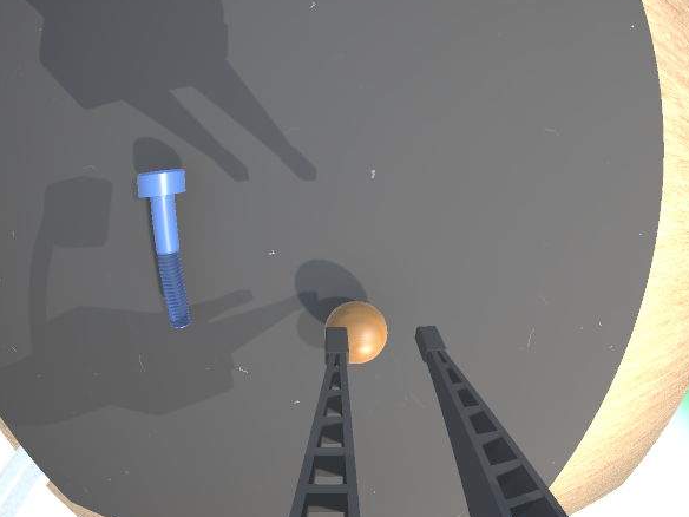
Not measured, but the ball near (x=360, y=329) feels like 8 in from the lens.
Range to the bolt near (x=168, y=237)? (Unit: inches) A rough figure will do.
About 6 in
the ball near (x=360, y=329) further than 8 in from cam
No
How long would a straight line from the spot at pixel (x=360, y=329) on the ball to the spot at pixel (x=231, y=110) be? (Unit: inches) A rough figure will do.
About 6 in
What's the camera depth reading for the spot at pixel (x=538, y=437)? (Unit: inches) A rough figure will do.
About 11 in
